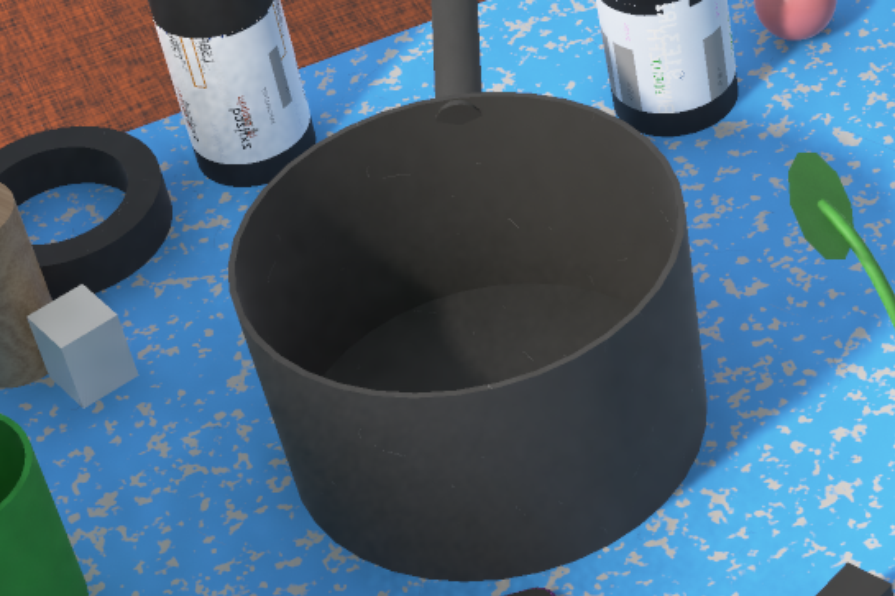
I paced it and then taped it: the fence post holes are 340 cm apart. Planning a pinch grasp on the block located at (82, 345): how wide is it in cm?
~4 cm
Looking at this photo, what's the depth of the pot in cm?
~136 cm
